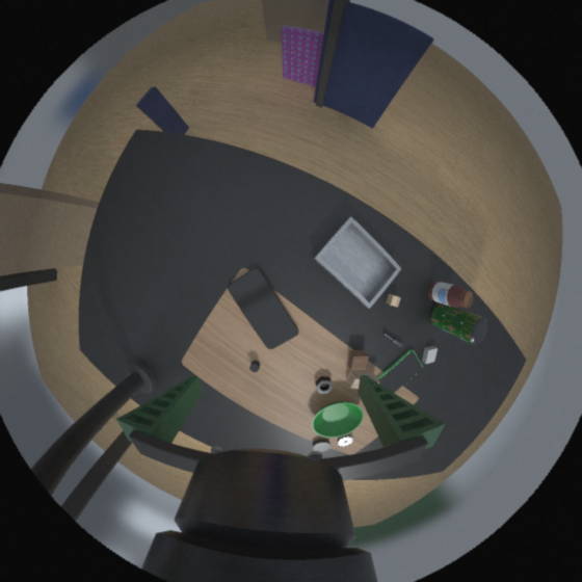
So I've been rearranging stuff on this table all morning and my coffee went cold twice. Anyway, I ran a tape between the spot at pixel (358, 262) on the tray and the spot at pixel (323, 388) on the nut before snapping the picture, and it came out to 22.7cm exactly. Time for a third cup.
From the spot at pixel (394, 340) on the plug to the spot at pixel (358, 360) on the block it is 7.8cm.
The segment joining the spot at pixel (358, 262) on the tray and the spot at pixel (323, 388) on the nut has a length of 22.7cm.
